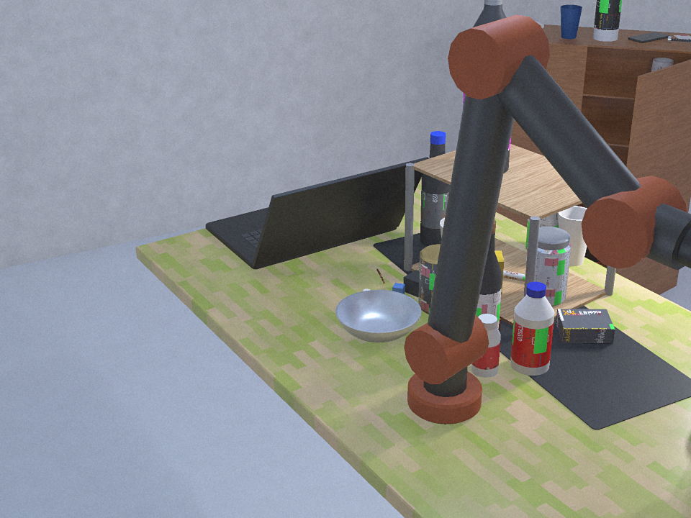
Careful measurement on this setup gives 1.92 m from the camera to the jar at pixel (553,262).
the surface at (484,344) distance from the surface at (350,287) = 0.5 m
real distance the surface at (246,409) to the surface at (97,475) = 0.58 m
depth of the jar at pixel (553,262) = 1.92 m
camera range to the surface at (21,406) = 3.52 m
